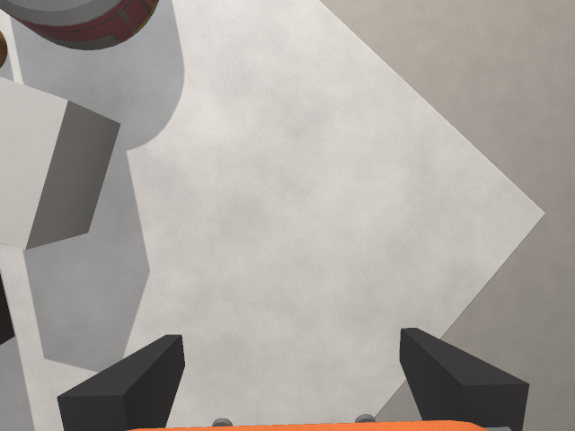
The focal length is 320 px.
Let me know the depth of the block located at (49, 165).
The distance from the camera to the block located at (49, 165) is 0.132m.
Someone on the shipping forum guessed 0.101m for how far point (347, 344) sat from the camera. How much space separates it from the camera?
The camera is separated from point (347, 344) by 0.204m.
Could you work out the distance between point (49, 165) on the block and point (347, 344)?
The vector from point (49, 165) on the block to point (347, 344) has a length of 0.187m.
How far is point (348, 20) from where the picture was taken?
The distance between the lens and point (348, 20) is 0.896m.
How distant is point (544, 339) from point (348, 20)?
Point (348, 20) and point (544, 339) are 1.185m apart.
